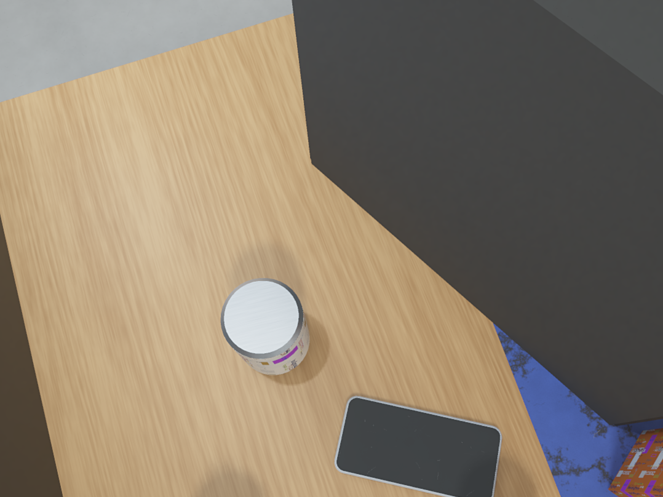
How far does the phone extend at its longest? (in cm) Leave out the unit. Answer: 16
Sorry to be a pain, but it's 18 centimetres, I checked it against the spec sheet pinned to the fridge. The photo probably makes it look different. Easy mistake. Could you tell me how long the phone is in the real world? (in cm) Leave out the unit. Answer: 18
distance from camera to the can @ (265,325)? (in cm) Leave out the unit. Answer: 65
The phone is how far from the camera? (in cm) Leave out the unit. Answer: 72
